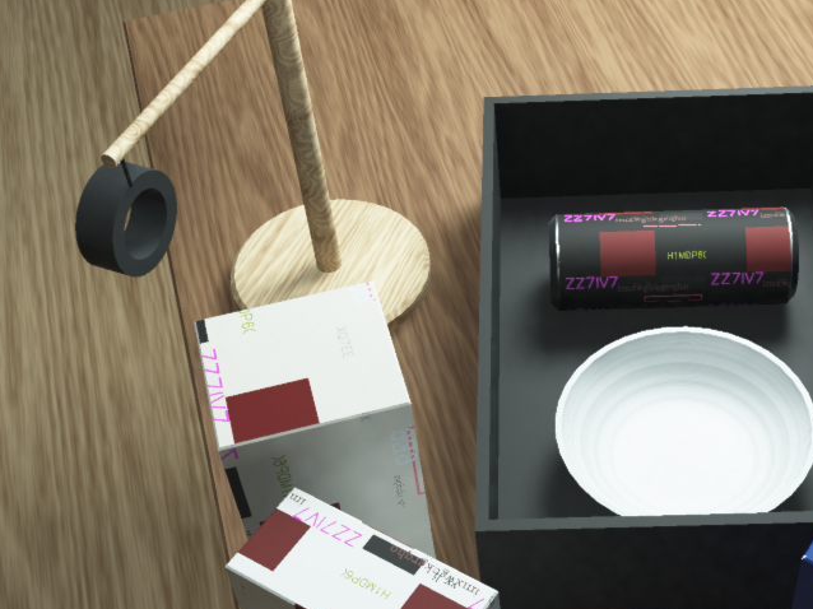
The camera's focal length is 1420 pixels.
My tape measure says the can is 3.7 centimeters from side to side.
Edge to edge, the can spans 3.7 centimeters.
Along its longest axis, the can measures 9.7 centimeters.
